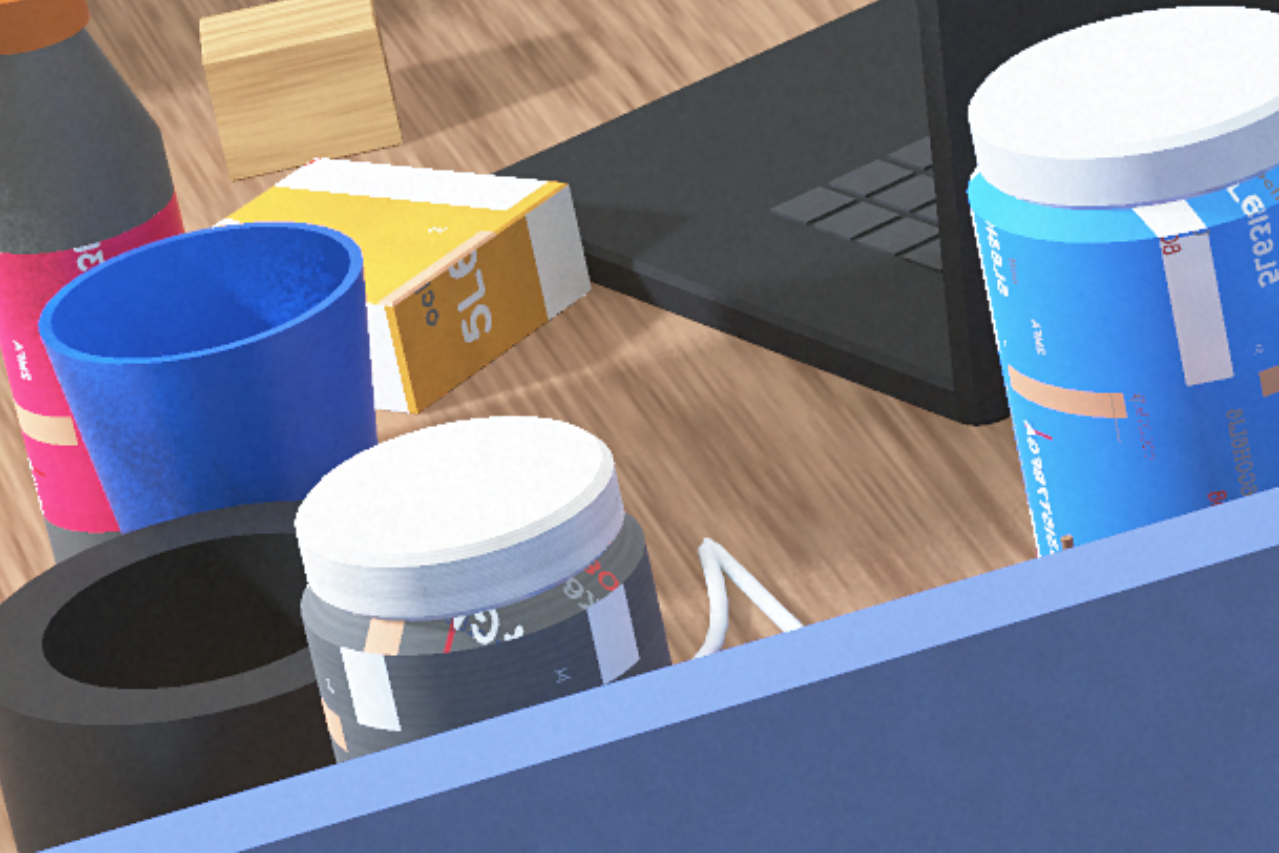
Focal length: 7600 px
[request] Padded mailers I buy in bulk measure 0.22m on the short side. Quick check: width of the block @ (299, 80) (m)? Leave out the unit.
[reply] 0.05
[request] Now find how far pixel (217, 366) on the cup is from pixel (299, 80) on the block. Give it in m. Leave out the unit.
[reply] 0.33
